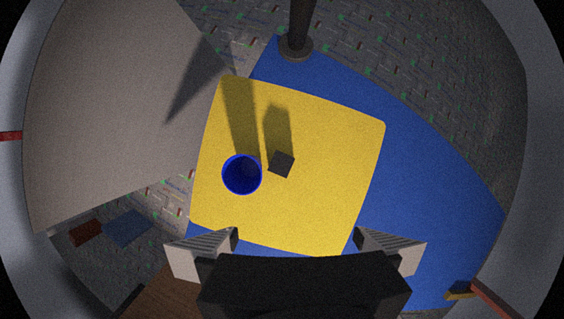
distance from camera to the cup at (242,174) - 44.2 cm.
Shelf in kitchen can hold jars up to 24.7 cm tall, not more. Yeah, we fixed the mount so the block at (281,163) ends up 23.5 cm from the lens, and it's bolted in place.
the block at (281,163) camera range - 23.5 cm.
